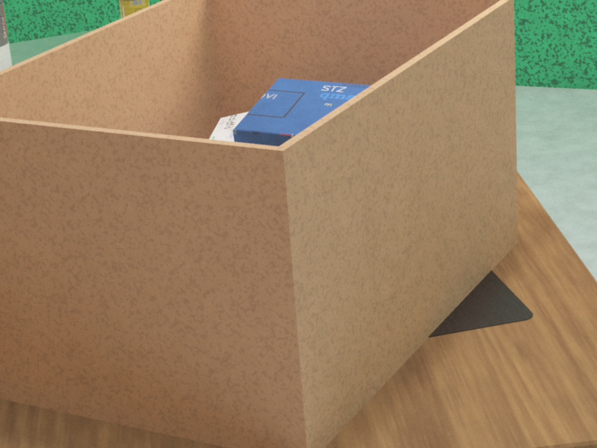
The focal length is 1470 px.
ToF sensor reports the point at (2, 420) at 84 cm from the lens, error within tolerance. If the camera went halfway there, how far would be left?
42 cm
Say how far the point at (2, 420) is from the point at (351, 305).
21 cm
